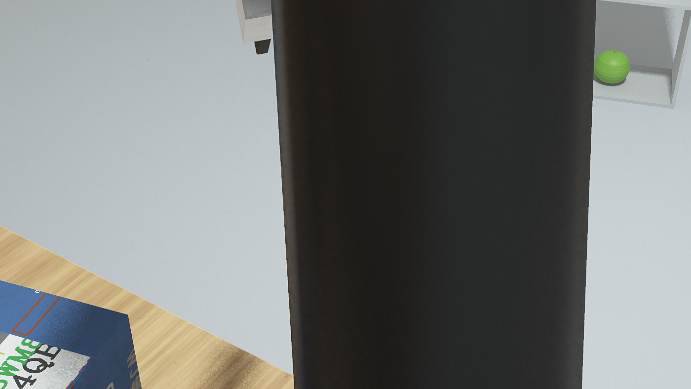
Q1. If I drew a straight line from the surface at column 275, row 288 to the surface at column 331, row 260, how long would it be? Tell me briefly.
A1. Around 1494 millimetres, point to point.

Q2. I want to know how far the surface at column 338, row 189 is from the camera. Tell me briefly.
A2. 208 millimetres or so.

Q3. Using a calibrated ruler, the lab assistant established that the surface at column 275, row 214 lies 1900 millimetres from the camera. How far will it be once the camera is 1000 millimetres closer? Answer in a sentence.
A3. That comes to 900 millimetres.

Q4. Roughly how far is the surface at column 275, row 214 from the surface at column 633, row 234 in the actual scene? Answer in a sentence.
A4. It comes to 665 millimetres.

